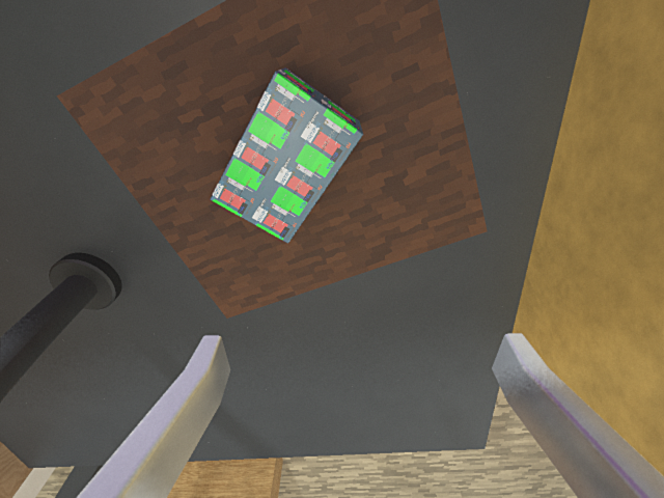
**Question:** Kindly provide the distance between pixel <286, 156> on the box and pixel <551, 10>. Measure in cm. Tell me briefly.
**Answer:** Straight-line distance, pixel <286, 156> on the box to pixel <551, 10>: 29.2 cm.

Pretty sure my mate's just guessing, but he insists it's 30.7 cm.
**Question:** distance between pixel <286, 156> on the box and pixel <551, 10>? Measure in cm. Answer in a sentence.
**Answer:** The distance from pixel <286, 156> on the box to pixel <551, 10> is 29.2 cm.

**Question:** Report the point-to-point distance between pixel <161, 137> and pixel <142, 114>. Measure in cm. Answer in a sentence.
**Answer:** Pixel <161, 137> and pixel <142, 114> are 2.9 cm apart.

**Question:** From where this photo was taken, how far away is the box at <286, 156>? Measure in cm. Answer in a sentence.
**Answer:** In camera coordinates, the box at <286, 156> has a depth of 33.1 cm.

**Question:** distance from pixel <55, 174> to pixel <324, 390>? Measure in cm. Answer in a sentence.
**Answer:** Going straight from pixel <55, 174> to pixel <324, 390> covers 52.4 cm.

